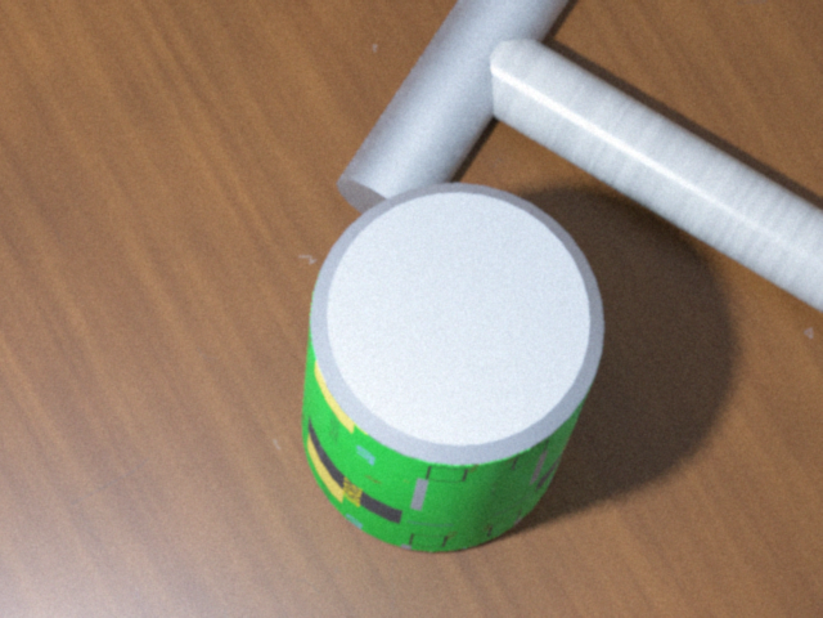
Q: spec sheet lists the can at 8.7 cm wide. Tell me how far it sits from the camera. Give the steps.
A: Actual size = 8.7 cm (from the question)
Edges: (307, 352), (590, 383)
Size in pixels = √((590 - 307)² + (383 - 352)²) = 285 px
Focal length ≈ 3170 px
Distance from the camera = focal length · actual size / size in pixels = 3170 · 8.7 / 285 = 96.8 cm
